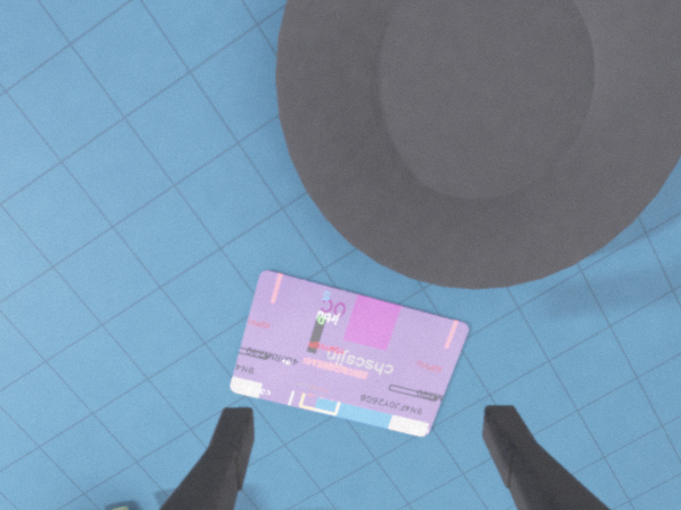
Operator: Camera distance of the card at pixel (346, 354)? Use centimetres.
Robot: 19.4
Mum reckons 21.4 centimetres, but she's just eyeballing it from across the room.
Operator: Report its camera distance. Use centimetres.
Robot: 19.4
